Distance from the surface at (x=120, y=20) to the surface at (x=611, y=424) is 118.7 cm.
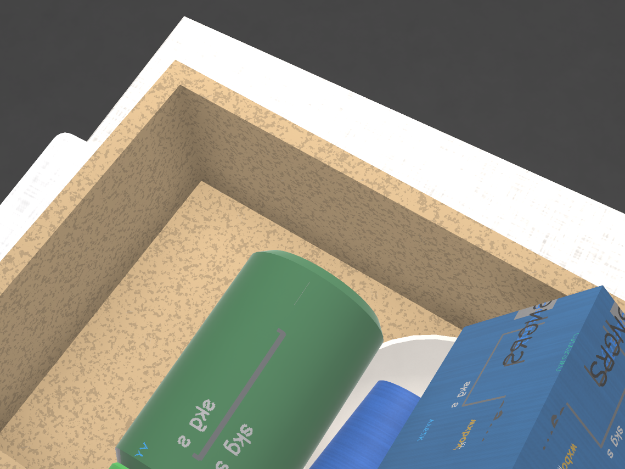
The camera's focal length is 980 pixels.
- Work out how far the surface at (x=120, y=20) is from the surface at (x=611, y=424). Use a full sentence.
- The distance from the surface at (x=120, y=20) to the surface at (x=611, y=424) is 118.7 cm.
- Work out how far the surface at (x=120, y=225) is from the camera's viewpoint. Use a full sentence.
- The distance between the lens and the surface at (x=120, y=225) is 45.1 cm.
